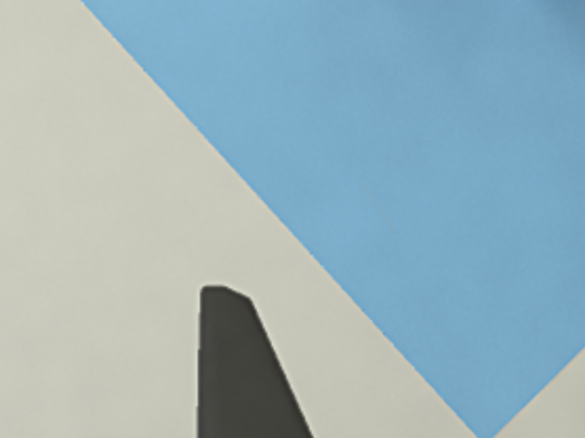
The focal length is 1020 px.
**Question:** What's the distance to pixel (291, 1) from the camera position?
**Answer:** 263 mm

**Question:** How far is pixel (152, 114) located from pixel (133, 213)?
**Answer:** 26 mm

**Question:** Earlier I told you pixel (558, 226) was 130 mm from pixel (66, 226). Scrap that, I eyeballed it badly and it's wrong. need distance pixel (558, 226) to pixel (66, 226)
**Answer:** 128 mm

